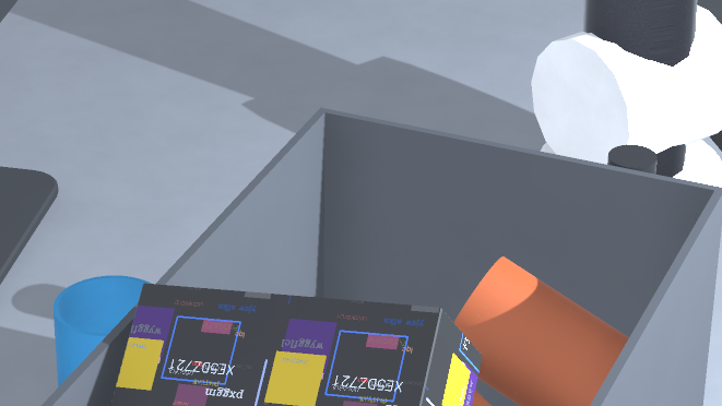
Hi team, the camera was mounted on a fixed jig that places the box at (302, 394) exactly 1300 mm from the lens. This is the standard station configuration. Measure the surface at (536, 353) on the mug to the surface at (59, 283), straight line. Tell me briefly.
Straight line: 530 mm.

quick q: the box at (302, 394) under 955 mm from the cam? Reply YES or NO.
NO.

